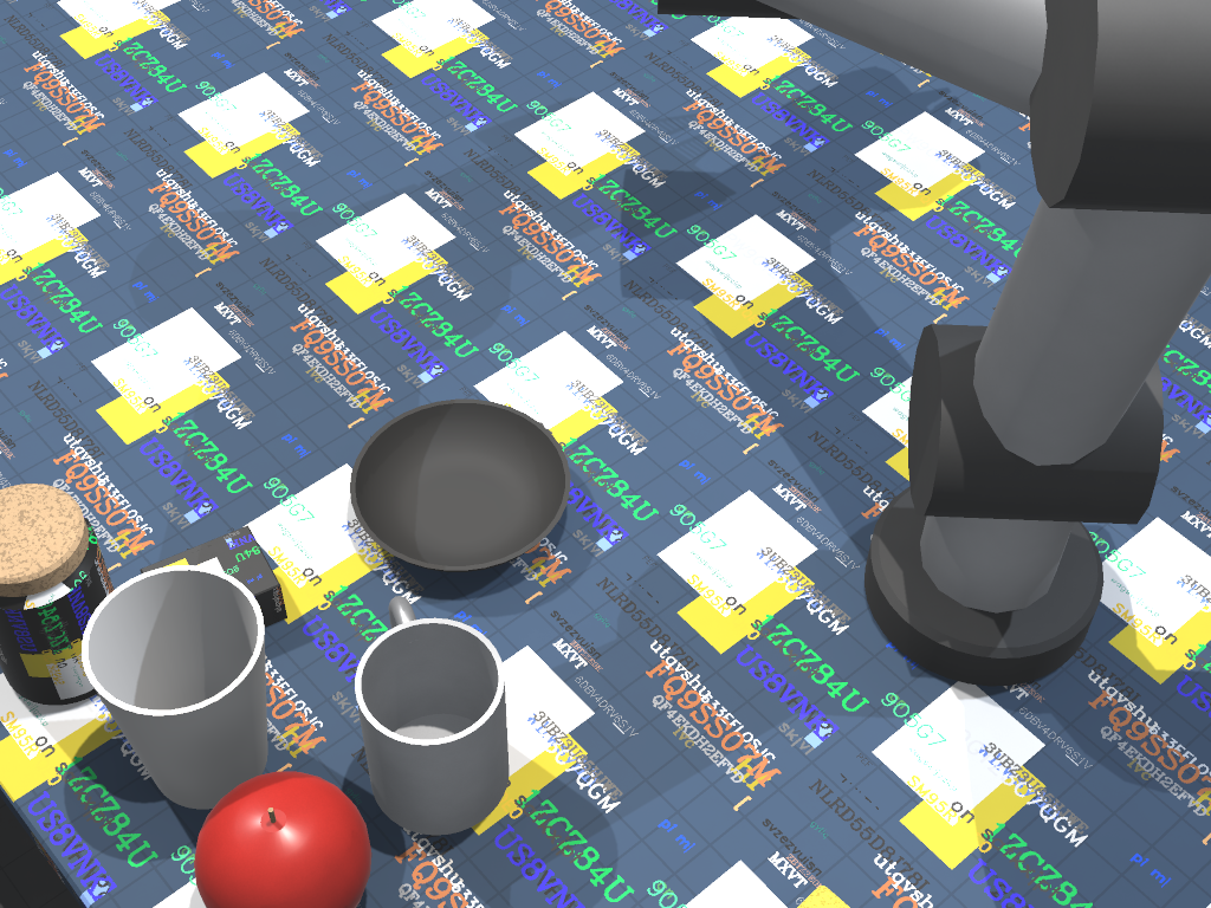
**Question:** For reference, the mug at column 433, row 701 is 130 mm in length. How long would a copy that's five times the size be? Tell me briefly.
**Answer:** That comes to 650 mm.

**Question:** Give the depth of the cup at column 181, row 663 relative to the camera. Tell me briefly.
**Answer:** 1065 mm.

